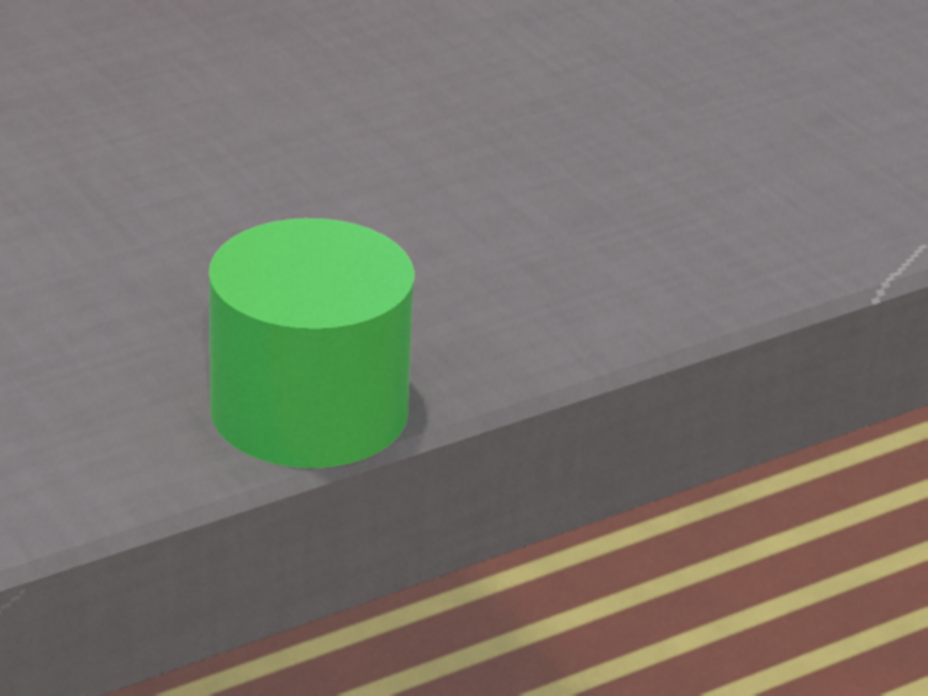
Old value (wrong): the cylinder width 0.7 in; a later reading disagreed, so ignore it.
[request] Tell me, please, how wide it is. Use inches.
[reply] 1.2 in.
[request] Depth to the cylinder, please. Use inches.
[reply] 16.3 in.
